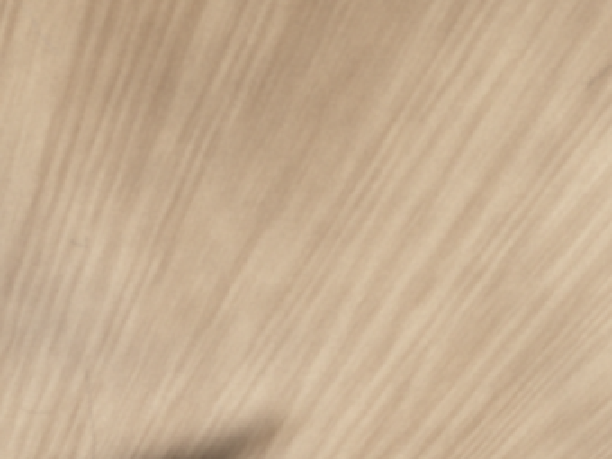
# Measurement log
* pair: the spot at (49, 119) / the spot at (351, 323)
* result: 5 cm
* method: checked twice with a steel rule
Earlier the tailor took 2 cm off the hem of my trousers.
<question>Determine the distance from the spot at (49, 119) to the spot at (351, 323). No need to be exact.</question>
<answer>5 cm</answer>
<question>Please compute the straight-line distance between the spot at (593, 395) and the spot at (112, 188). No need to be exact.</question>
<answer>8 cm</answer>
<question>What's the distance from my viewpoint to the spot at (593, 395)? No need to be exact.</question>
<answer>12 cm</answer>
